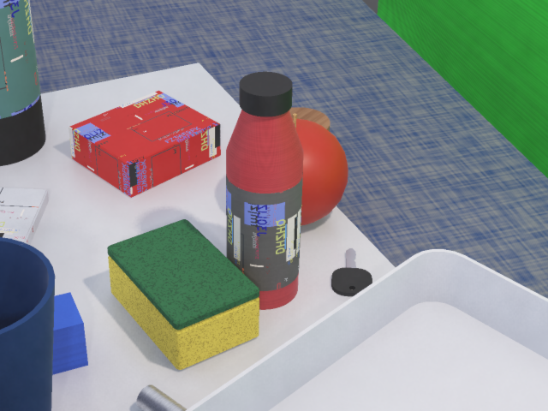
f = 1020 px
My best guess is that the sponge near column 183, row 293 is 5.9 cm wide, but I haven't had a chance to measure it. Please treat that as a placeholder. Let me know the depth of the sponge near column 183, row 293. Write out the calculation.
Real size ≈ 6.5 cm
Endpoints: (141, 326), (224, 256)
Apparent size = √((224 - 141)² + (326 - 256)²) = 109 px
Depth = focal length × real size / apparent size = 1020 × 6.5 / 109 = 60.8 cm
